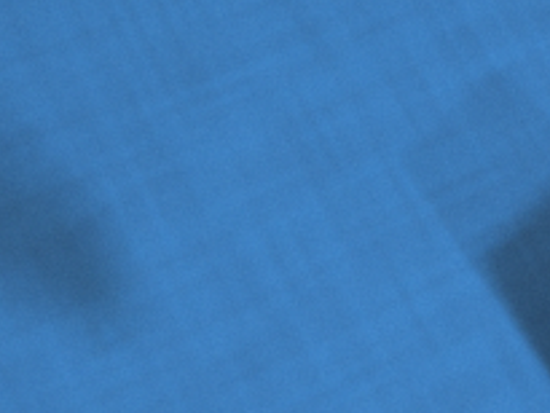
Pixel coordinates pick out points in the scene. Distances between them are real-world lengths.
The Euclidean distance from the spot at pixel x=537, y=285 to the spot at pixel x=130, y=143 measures 100 millimetres.
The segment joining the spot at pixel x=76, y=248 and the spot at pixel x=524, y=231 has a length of 104 millimetres.
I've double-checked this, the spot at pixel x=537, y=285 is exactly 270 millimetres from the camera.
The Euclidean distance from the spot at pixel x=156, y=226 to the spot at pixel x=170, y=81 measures 37 millimetres.
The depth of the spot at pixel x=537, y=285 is 270 millimetres.
